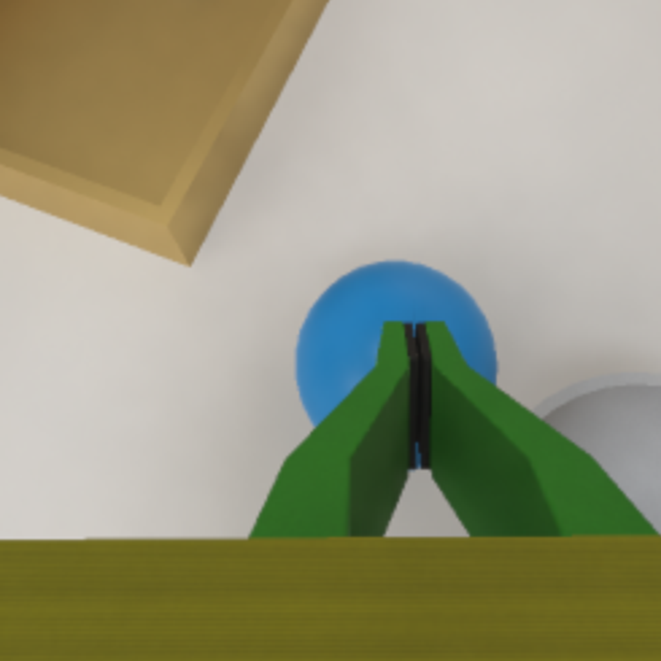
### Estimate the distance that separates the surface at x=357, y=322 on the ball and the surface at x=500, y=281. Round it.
3 in

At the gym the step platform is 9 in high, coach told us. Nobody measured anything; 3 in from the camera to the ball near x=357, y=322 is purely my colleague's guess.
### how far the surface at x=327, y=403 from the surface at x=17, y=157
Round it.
4 in

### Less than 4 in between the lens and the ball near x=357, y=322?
No

